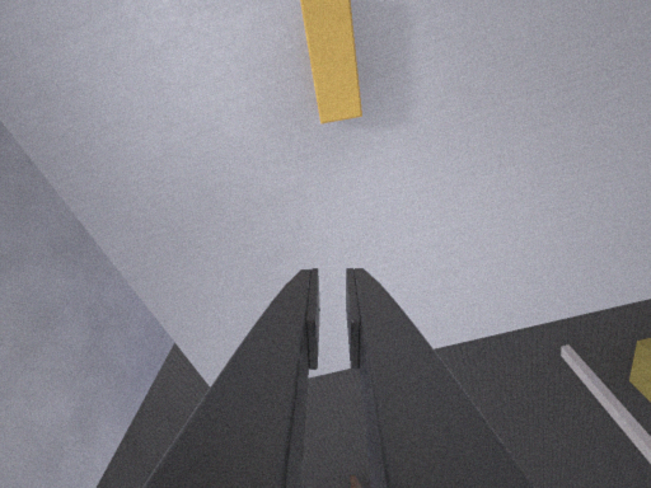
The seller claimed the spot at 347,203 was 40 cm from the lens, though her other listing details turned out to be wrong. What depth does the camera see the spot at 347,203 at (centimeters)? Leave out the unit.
30.9

